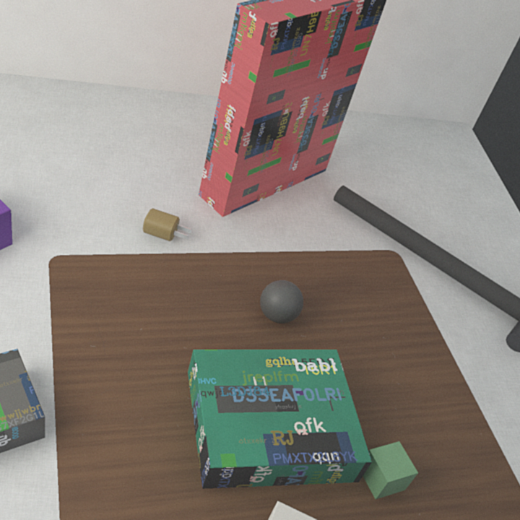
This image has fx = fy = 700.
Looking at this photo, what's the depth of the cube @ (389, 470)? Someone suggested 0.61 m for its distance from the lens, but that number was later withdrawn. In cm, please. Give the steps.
Physical size ≈ 4.7 cm
Edges: (365, 481), (409, 458)
Size in pixels = √((409 - 365)² + (481 - 458)²) = 50 px
Distance from the camera = focal length × physical size / size in pixels = 700 × 4.7 / 50 = 65.8 cm
